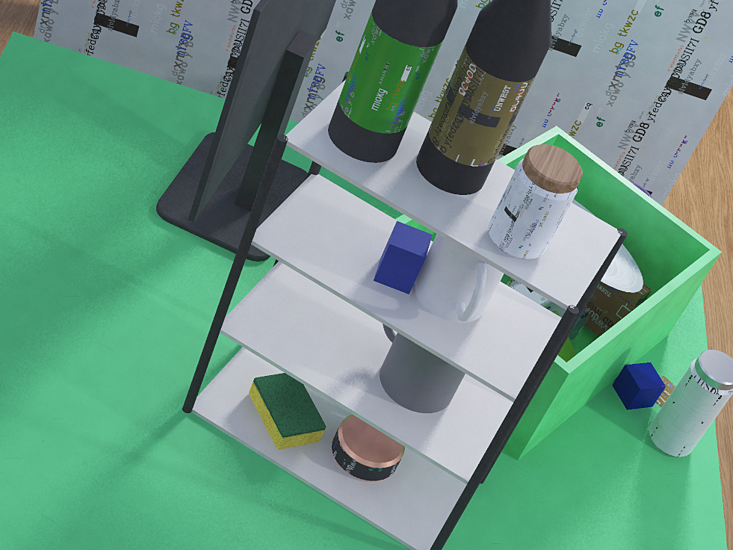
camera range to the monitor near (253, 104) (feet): 6
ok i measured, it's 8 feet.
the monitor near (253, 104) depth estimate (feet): 8
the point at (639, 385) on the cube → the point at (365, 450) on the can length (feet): 2
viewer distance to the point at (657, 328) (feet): 9
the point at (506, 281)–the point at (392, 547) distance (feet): 2
